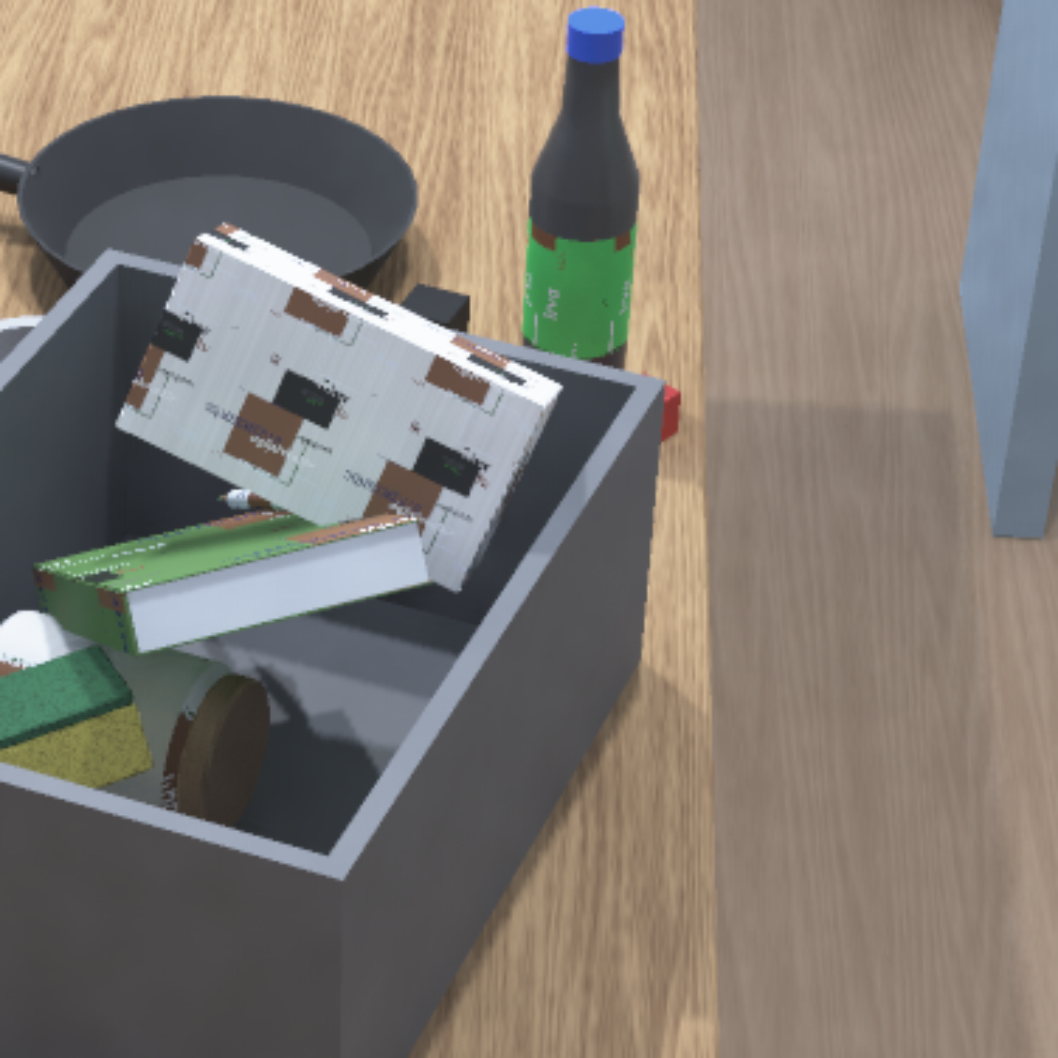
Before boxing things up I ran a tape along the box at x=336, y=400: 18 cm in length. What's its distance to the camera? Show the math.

Physical size ≈ 18.0 cm (from the question)
Edges: (161, 320), (511, 489)
Size in pixels = sqrt((511 - 161)^2 + (489 - 320)^2) = 389 px
Focal length ≈ 3330 px
Distance from the camera = focal length * physical size / size in pixels = 3330 * 18.0 / 389 = 154.1 cm
